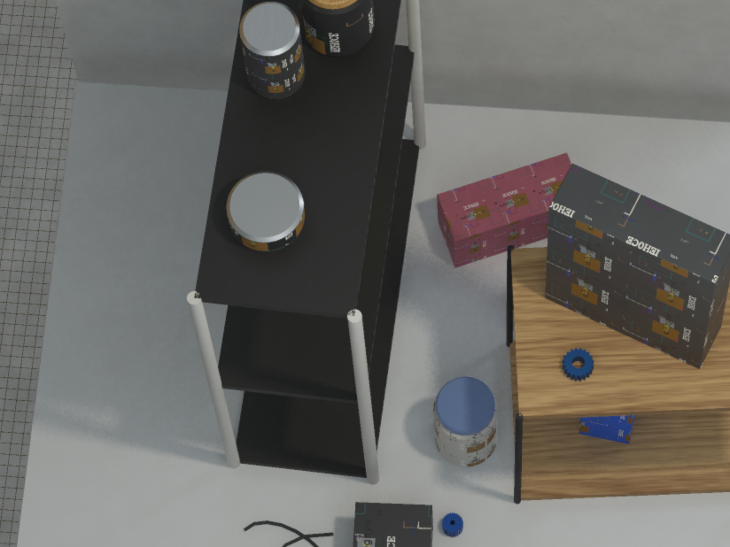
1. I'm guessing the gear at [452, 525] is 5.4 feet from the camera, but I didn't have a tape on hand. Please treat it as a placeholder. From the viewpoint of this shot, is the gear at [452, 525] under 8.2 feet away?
no
